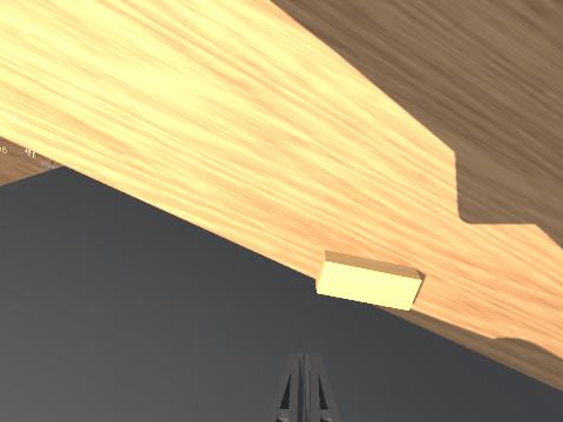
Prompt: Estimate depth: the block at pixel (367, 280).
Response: Approx. 16.8 centimetres.

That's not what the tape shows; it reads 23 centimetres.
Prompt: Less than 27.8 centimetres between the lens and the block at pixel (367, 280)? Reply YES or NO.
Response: YES.

